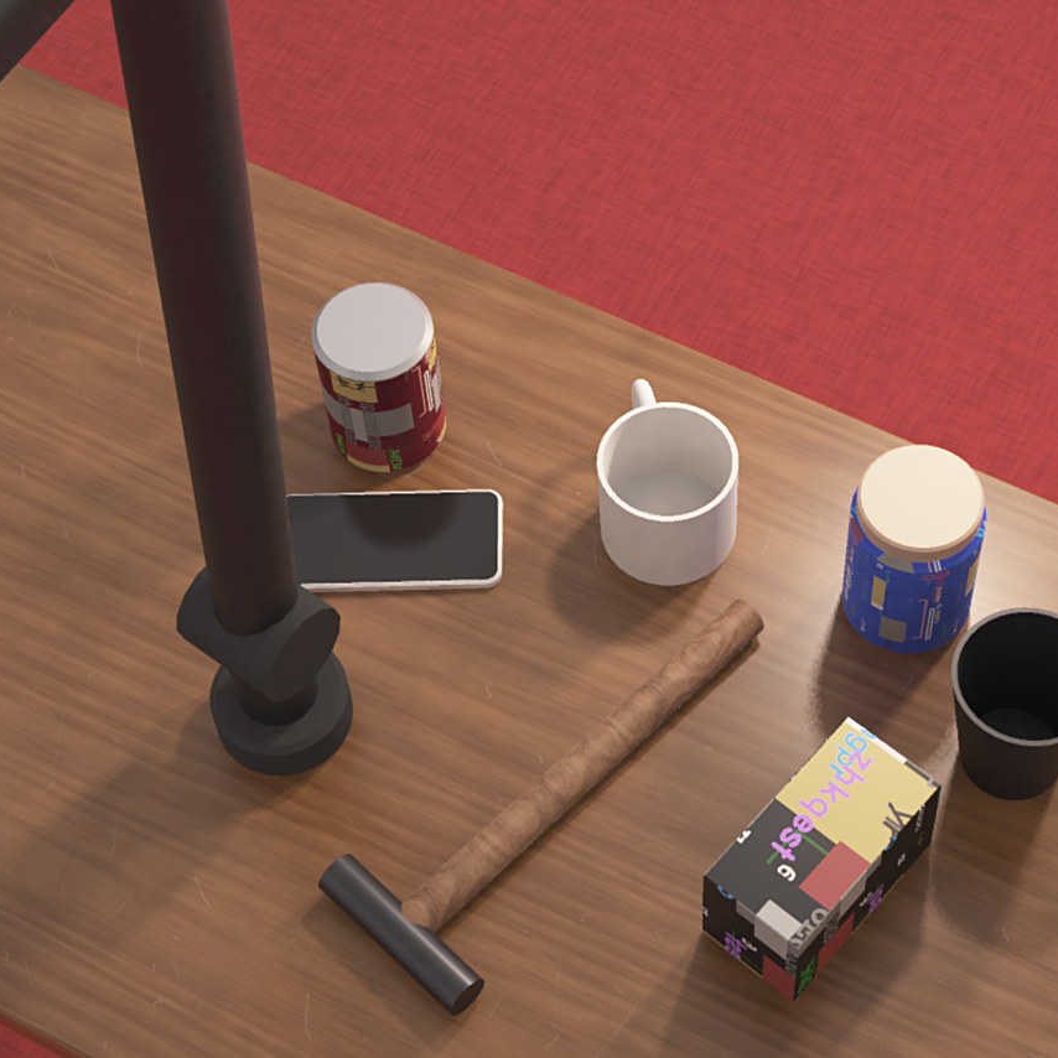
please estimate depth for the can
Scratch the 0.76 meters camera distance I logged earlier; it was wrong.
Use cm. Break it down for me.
Actual size ≈ 7.2 cm
Opposite edges: (320, 387), (438, 367)
Apparent size = √((438 − 320)² + (387 − 367)²) = 120 px
Focal length ≈ 2590 px
Depth = focal length × actual size / apparent size = 2590 × 7.2 / 120 = 155.4 cm
